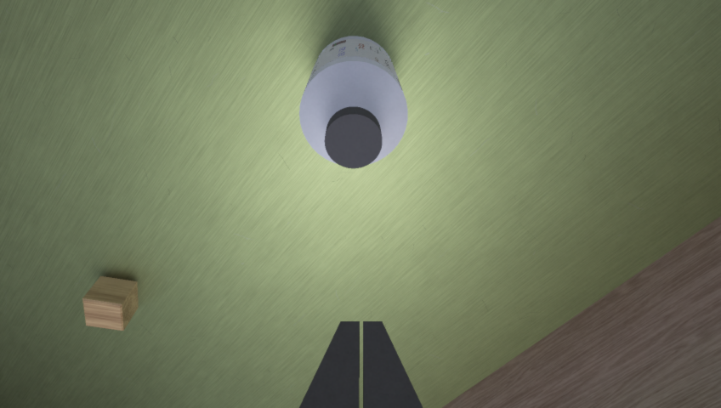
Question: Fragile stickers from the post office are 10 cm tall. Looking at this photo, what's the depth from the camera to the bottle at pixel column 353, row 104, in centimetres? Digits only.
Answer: 22.8

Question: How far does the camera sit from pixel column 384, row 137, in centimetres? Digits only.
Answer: 24.3

